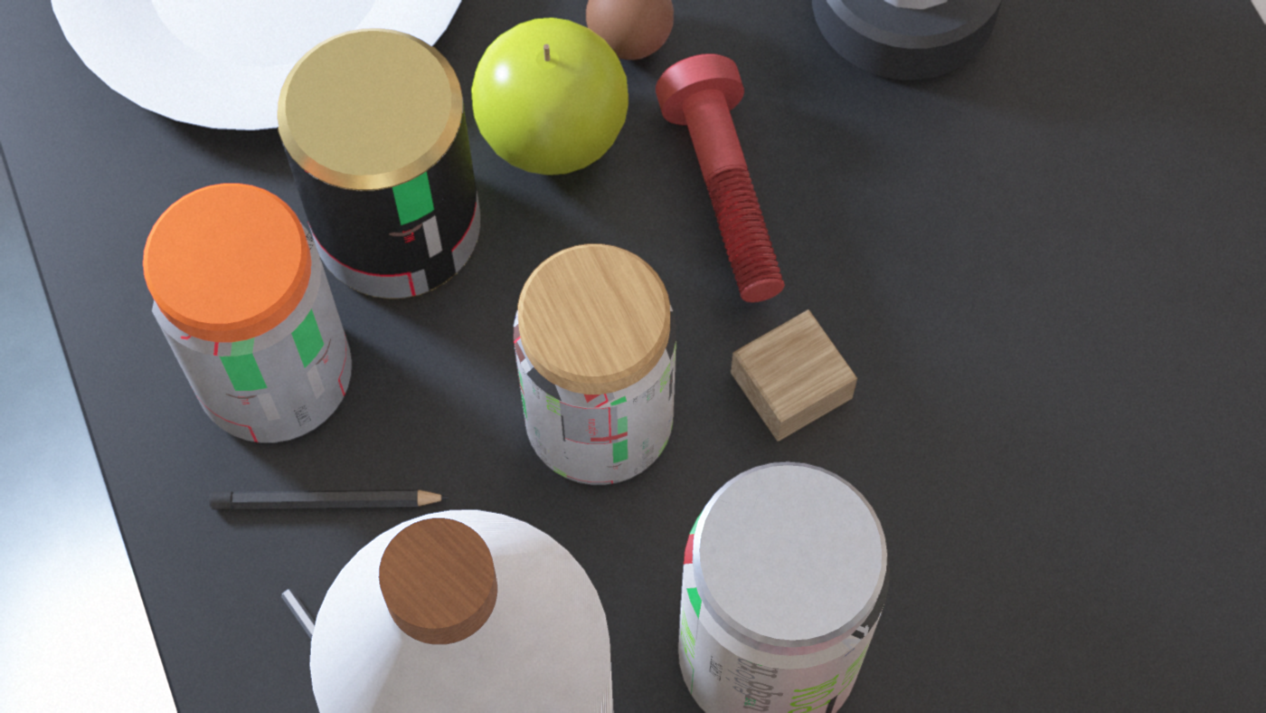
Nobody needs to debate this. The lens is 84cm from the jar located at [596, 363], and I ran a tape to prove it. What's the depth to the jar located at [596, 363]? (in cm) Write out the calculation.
Depth: about 84.0 cm (as stated)
There's nothing to calculate: the depth is 84.0 cm.
